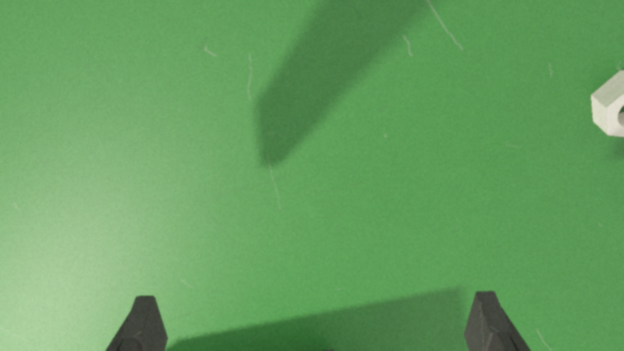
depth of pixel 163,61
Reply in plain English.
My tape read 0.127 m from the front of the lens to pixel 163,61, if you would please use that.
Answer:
The depth is 0.127 m.
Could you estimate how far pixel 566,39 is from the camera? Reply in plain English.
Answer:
The camera is 0.125 m from pixel 566,39.
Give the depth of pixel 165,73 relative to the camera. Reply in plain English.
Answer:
The camera is 0.129 m from pixel 165,73.
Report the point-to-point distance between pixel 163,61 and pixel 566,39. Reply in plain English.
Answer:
Straight line: 0.109 m.
